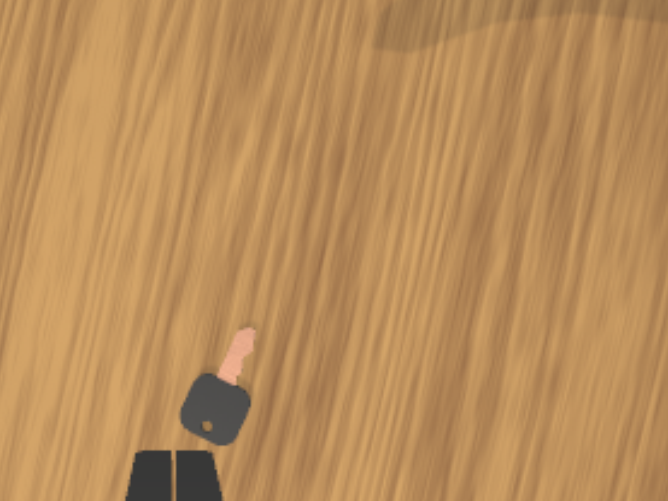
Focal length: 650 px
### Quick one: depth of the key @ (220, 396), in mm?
218

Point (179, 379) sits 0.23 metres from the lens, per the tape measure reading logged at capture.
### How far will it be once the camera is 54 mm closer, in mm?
176

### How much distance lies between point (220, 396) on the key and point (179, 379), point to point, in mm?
17

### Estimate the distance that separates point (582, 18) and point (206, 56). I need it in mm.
125

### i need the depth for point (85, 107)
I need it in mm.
234

